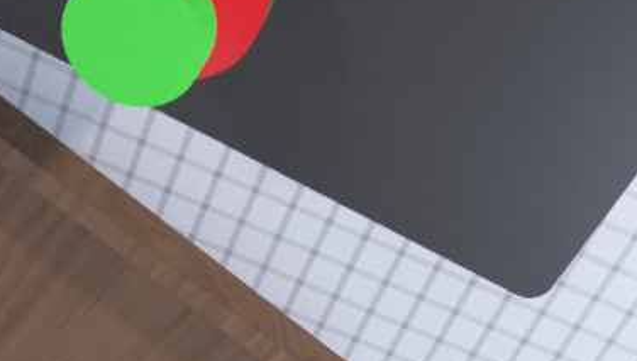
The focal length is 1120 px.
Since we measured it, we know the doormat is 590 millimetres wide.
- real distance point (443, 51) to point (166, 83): 124 millimetres
